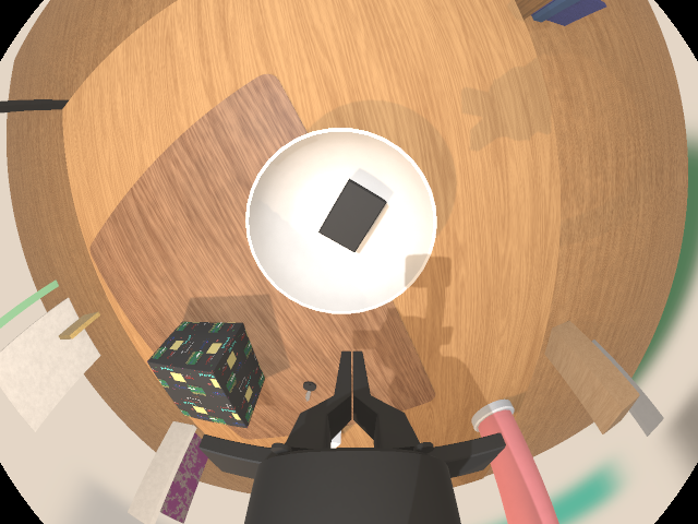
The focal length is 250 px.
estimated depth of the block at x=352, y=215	22.2 cm.
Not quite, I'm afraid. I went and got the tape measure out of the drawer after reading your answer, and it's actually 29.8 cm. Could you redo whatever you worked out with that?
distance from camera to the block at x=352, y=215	29.8 cm.
